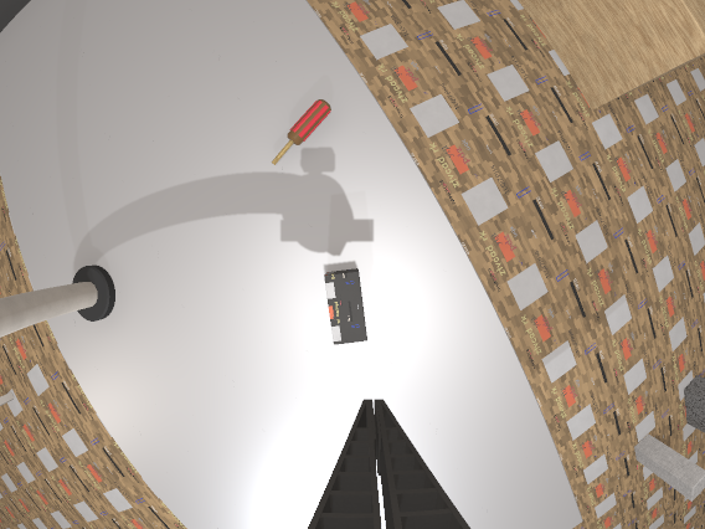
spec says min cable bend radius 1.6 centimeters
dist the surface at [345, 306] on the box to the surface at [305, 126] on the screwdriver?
I get 24.4 centimeters.
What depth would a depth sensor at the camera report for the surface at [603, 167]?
That's 108.9 centimeters.
